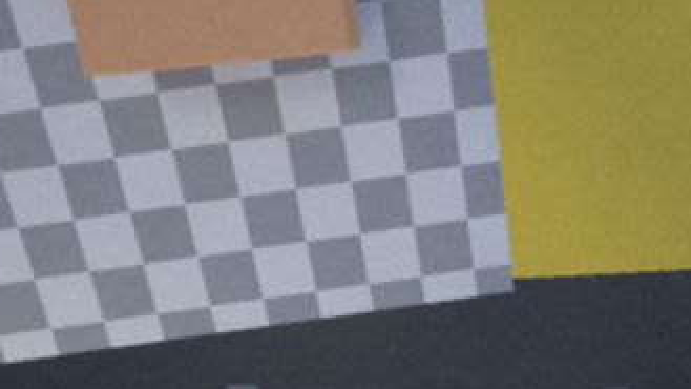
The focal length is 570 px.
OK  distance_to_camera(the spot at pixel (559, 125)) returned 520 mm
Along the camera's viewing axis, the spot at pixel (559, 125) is 520 mm out.
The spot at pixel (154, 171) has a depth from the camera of 577 mm.
